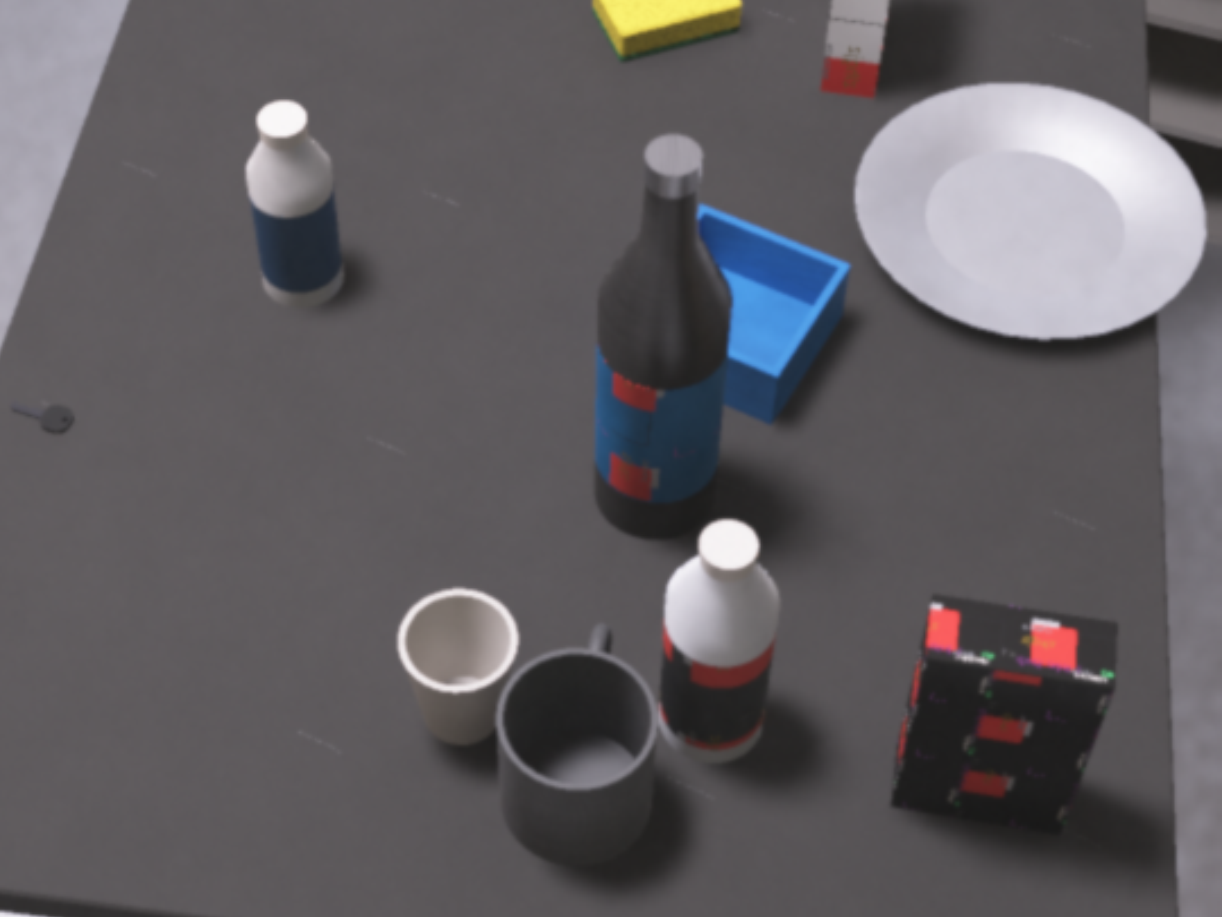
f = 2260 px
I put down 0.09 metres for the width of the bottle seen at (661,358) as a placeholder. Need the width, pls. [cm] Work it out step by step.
Distance ≈ 127.0 cm
Edge pixels: (599, 335), (728, 339)
Apparent span = √((728 − 599)² + (339 − 335)²) = 129 px
Real span = distance × apparent span / focal length = 127.0 × 129 / 2260 = 7.2 cm
